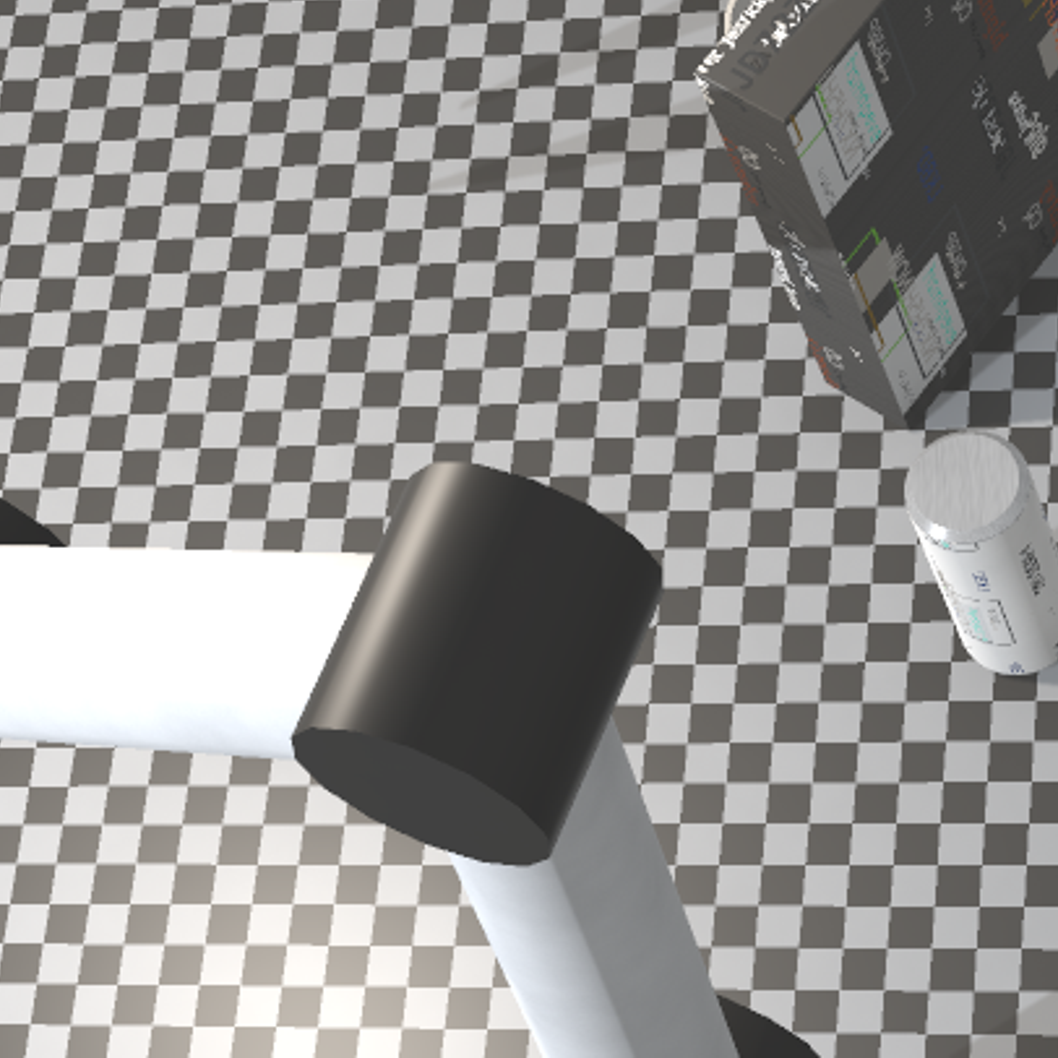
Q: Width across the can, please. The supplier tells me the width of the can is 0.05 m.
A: 0.05 m.
